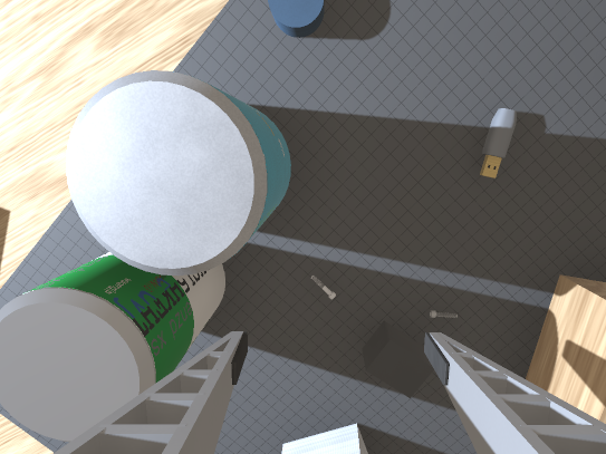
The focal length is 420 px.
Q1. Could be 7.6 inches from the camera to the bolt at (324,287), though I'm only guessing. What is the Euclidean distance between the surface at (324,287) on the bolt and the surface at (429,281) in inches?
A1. Around 2.7 inches.

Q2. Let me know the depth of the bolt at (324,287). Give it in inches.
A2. Maybe 10.5 inches.

